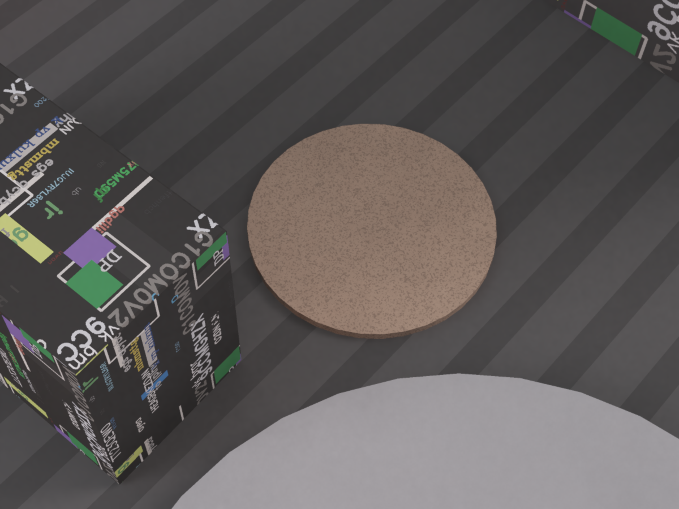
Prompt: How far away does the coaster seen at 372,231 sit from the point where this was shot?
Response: roughly 48.5 cm

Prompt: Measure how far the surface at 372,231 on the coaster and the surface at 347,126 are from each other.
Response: roughly 5.5 cm

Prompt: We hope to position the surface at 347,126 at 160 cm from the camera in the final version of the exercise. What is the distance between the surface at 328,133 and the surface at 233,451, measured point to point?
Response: roughly 15.8 cm

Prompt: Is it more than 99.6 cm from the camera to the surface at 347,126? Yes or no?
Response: no

